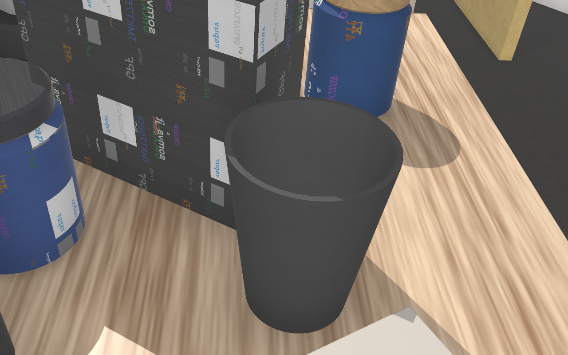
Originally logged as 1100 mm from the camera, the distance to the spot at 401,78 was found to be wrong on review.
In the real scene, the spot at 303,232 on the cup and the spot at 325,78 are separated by 233 mm, point to point.
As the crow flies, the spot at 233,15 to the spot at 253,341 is 167 mm.
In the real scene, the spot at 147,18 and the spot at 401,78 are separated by 301 mm, point to point.
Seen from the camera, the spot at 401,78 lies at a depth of 539 mm.
